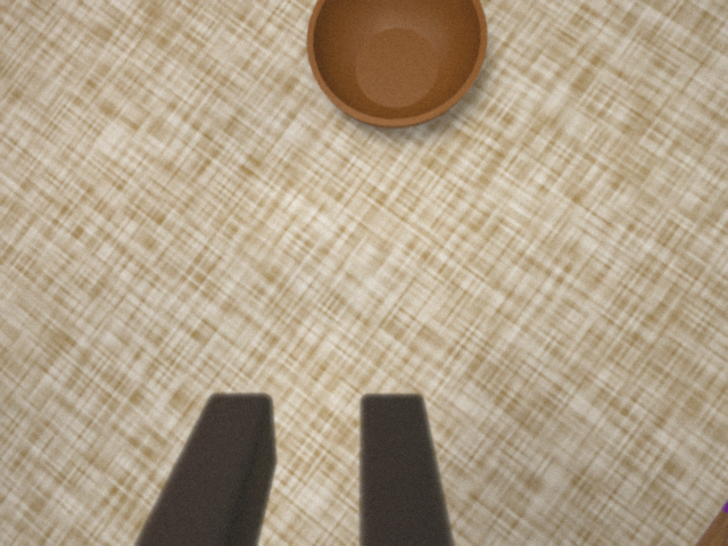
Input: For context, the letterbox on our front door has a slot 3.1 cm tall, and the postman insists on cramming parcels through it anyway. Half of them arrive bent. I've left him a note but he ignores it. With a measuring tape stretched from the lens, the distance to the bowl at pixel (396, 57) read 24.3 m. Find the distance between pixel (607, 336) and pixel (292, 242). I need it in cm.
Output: Estimated: 15.8 cm.
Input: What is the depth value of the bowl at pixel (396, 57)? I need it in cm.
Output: It looks closer to 24.3 cm, so I'd double-check that 24.3 m.
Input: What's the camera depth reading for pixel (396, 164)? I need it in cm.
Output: Its depth is about 24.3 cm.
